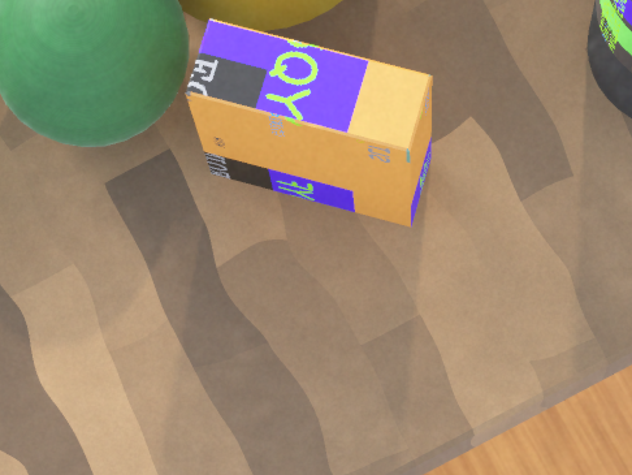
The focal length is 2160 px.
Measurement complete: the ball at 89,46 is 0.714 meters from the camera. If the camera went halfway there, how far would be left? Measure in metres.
That would be 0.357 meters.
